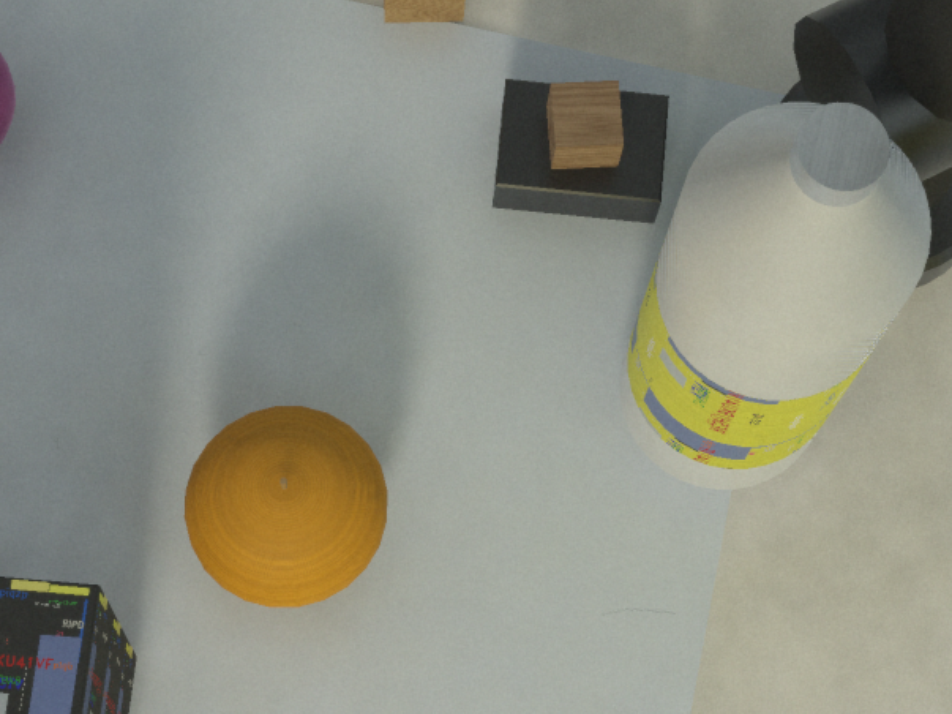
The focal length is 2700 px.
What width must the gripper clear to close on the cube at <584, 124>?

30 mm

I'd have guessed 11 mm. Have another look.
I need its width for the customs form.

30 mm

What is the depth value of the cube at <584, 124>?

1114 mm

